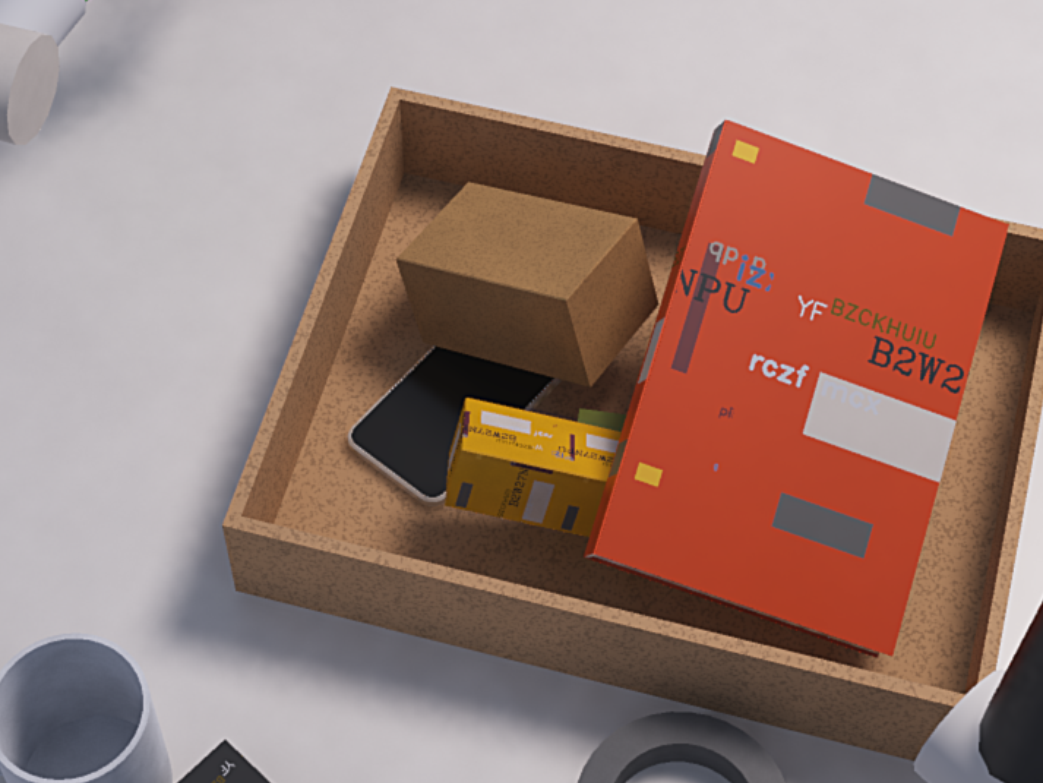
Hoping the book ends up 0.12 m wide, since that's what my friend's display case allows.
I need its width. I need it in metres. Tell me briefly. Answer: Edge to edge, the book spans 0.17 m.
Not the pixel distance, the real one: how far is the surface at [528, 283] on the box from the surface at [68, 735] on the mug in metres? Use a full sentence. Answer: As the crow flies, the surface at [528, 283] on the box to the surface at [68, 735] on the mug is 0.34 m.
